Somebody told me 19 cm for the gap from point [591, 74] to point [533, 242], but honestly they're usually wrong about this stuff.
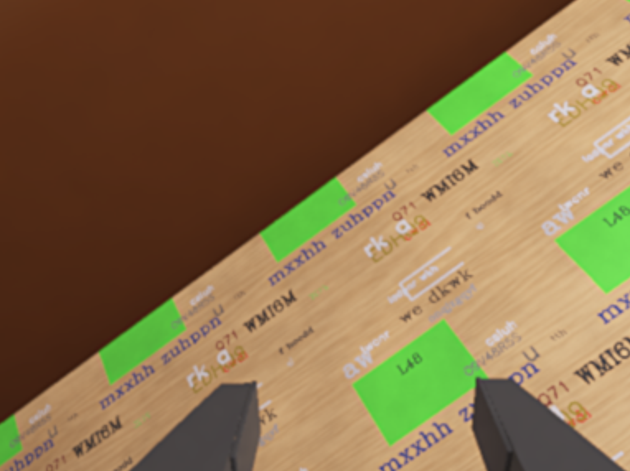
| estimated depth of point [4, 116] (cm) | 60 |
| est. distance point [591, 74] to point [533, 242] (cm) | 14 |
